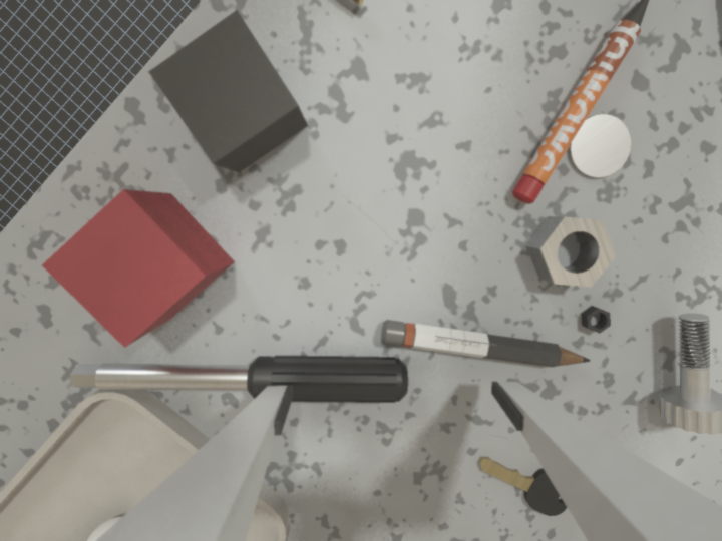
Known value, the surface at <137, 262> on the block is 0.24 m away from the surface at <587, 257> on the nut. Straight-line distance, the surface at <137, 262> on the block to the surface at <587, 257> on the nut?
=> 0.24 m
